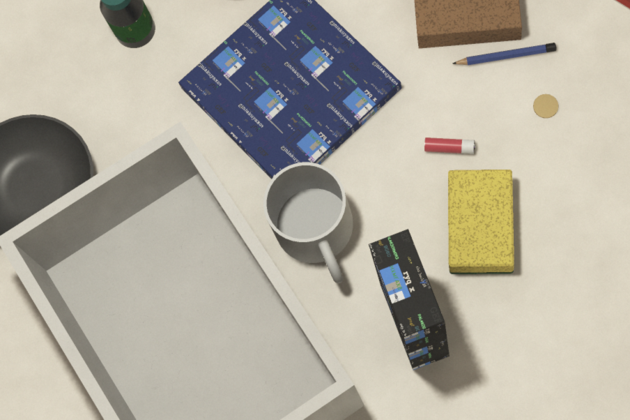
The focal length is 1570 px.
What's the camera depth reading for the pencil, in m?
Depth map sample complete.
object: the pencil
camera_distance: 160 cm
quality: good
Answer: 1.6
